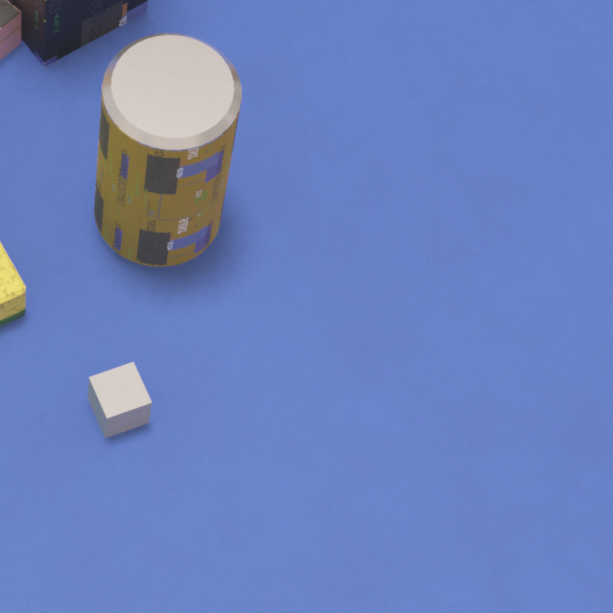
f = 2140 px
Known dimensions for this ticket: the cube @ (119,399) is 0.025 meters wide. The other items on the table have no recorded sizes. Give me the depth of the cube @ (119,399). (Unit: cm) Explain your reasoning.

Actual size: about 2.5 cm (your figure)
Edges: (92, 409), (146, 390)
Size in the image = sqrt((146 - 92)^2 + (409 - 390)^2) = 57 px
Distance = focal length * actual size / size in the image = 2140 * 2.5 / 57 = 93.9 cm
